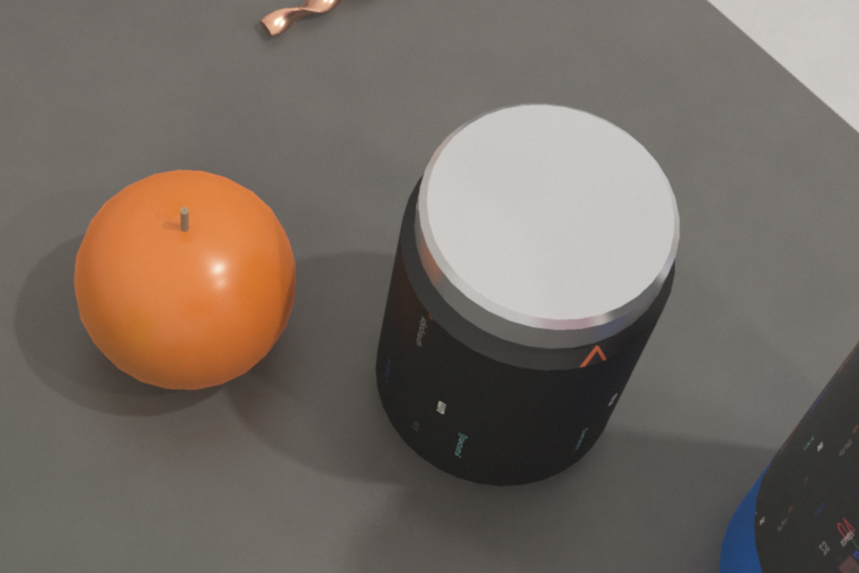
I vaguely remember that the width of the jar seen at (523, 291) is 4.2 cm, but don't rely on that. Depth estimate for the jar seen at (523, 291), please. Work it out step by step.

Real size ~ 7.6 cm
Edge pixels: (399, 233), (641, 353)
Apparent size = sqrt((641 - 399)**2 + (353 - 233)**2) = 270 px
Focal length ~ 1710 px
Distance = focal length * real size / apparent size = 1710 * 7.6 / 270 = 48.1 cm
